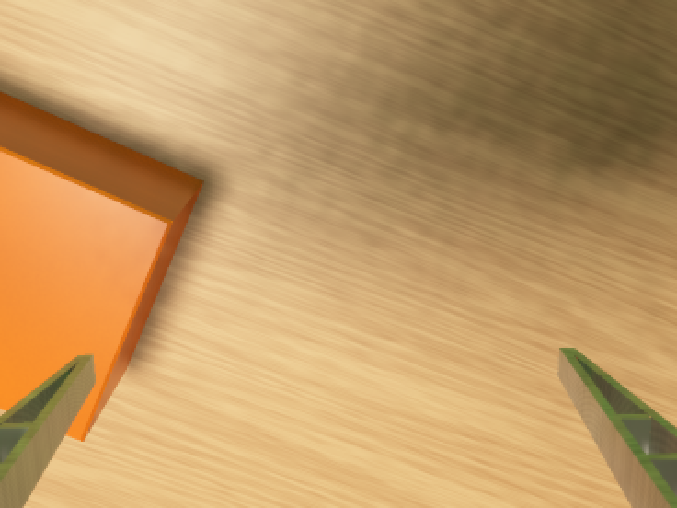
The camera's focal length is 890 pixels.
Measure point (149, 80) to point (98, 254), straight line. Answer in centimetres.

I get 5.7 cm.

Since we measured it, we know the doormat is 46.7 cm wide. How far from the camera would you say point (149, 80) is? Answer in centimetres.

Approximately 23.9 cm.

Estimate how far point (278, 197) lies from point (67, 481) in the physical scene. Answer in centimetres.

Roughly 11.4 cm in a straight line.

